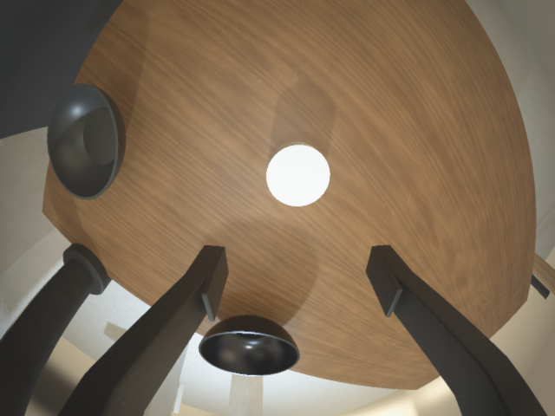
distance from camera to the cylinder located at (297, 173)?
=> Depth: 178 millimetres.
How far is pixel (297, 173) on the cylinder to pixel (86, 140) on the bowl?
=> My estimate is 234 millimetres.
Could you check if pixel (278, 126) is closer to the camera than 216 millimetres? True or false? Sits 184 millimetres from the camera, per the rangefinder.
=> True.
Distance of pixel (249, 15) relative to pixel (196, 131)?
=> I get 119 millimetres.
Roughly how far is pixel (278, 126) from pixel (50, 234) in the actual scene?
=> It comes to 1293 millimetres.
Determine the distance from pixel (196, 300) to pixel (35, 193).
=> 1467 millimetres
